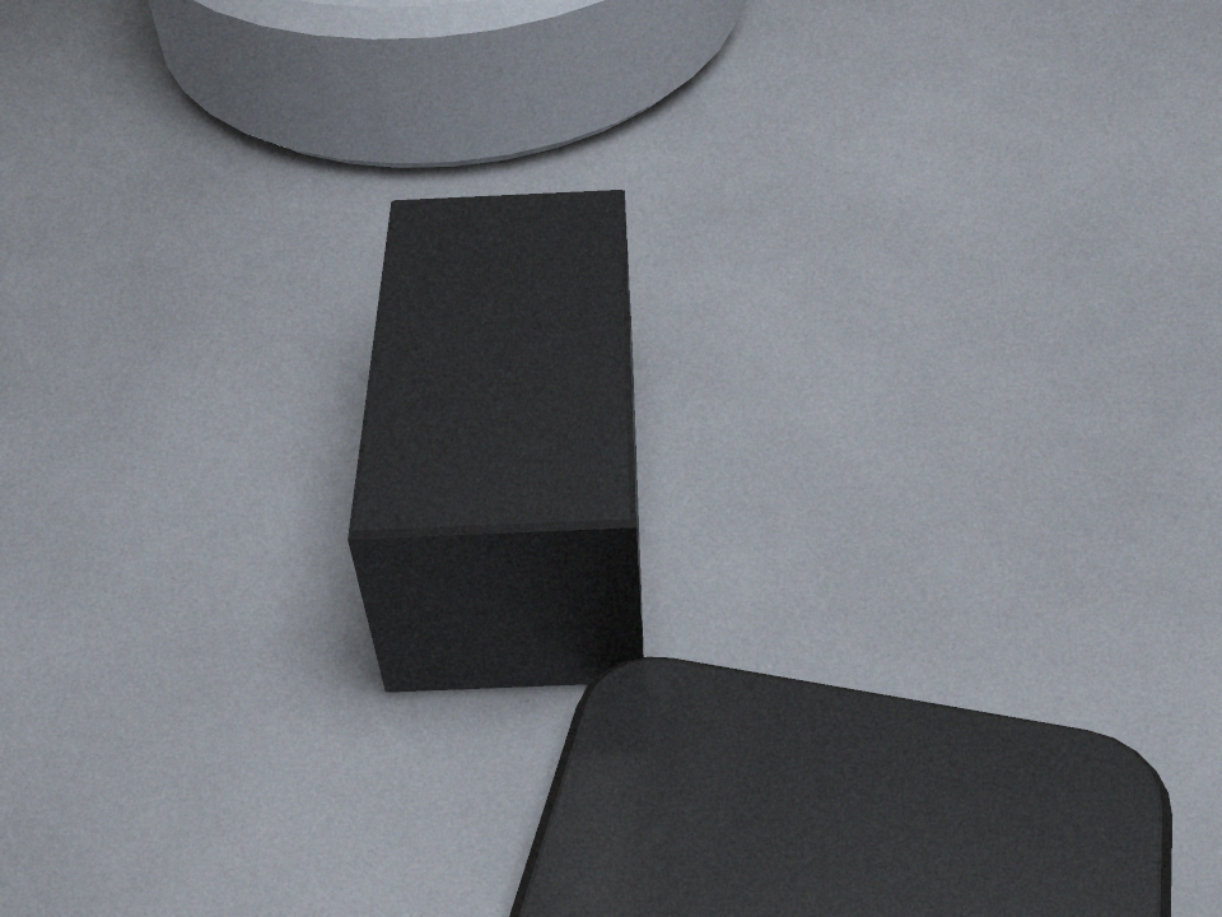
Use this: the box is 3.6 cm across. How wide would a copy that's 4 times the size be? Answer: 14.4 cm
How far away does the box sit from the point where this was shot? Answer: 21.3 cm
